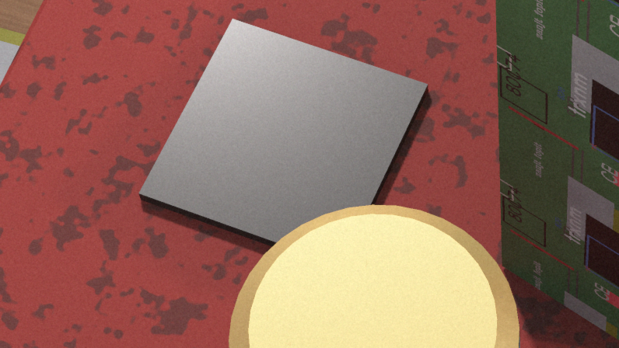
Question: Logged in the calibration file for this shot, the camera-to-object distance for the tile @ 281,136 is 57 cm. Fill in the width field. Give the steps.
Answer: Distance from the camera ≈ 57.0 cm (from the question)
Edge pixels: (185, 106), (386, 178)
Size in pixels = sqrt((386 - 185)^2 + (178 - 106)^2) = 214 px
Focal length ≈ 2240 px
Real size = distance from the camera * size in pixels / focal length = 57.0 * 214 / 2240 = 5.4 cm
